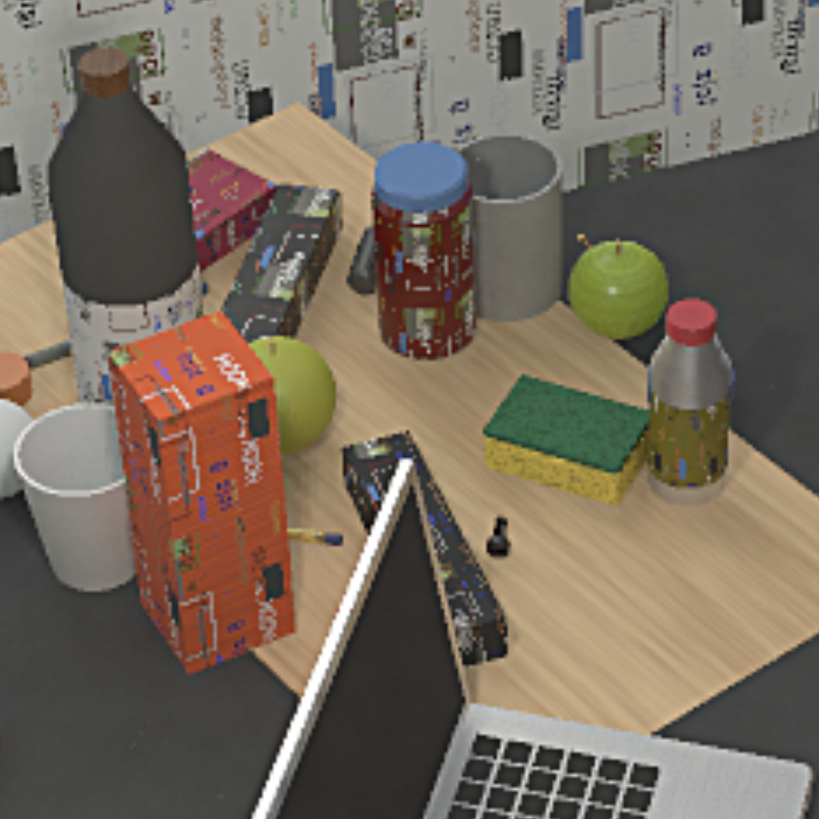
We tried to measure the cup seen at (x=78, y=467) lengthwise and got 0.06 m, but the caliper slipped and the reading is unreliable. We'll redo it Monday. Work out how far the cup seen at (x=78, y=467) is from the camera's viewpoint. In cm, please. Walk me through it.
Physical span: about 11.6 cm
Edges: (61, 410), (86, 590)
Span in pixels = sqrt((86 - 61)^2 + (590 - 410)^2) = 182 px
Focal length: about 3080 px
Depth = focal length * physical span / span in pixels = 3080 * 11.6 / 182 = 196.3 cm
